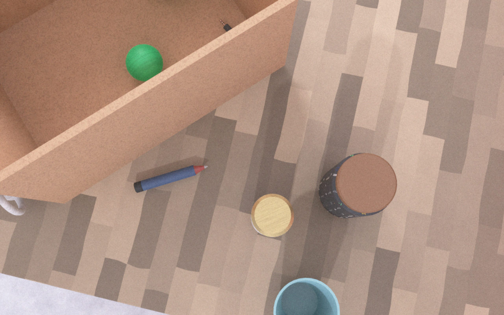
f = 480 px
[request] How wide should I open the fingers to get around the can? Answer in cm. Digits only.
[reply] 5.2
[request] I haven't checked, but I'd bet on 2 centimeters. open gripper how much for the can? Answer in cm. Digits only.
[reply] 5.2
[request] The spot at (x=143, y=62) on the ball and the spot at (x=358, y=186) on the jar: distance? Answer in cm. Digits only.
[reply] 35.5
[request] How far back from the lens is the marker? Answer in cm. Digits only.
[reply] 70.8
